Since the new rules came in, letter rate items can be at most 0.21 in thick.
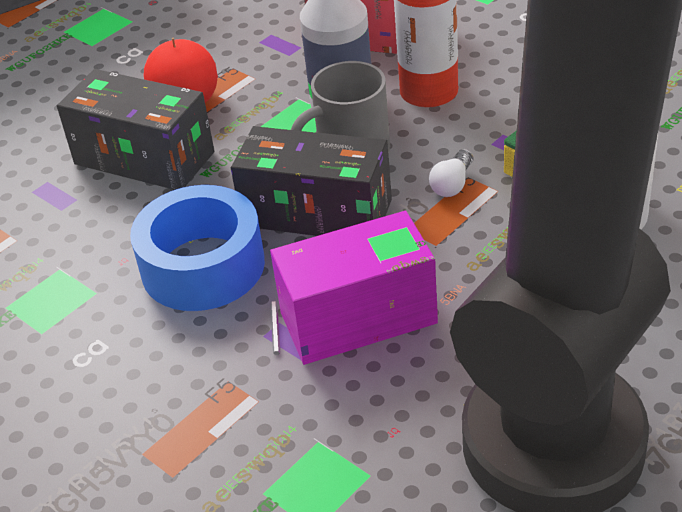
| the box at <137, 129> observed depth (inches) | 43 |
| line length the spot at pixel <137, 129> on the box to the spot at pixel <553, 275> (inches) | 20 |
